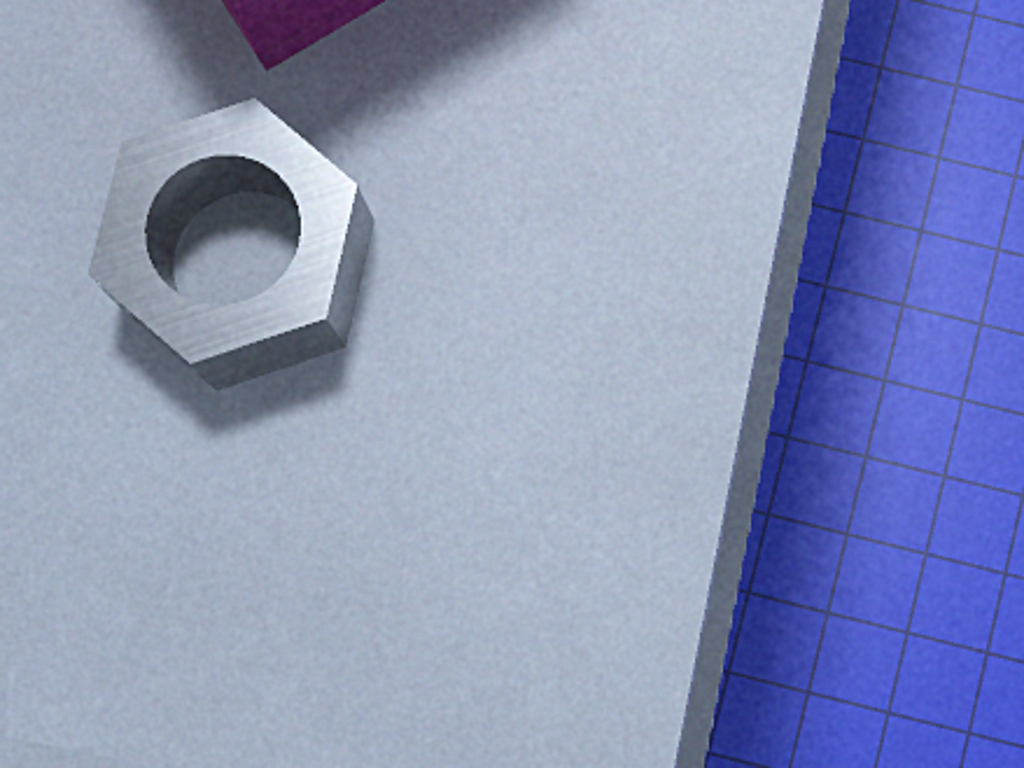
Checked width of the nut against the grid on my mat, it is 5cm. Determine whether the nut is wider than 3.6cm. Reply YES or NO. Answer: YES
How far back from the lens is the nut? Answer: 42.3cm from the camera.
